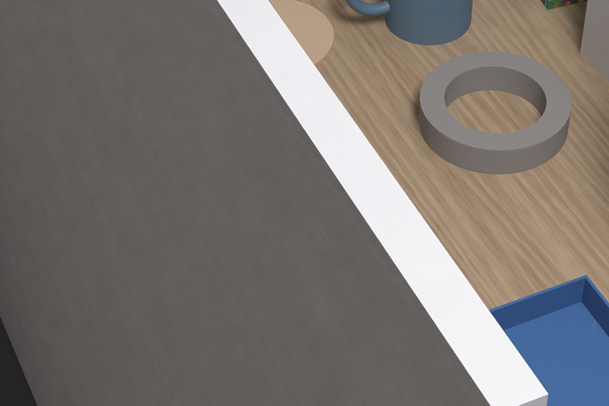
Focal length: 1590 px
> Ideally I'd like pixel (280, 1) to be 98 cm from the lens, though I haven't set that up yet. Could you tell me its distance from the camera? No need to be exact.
131 cm
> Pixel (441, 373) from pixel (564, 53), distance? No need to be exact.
73 cm
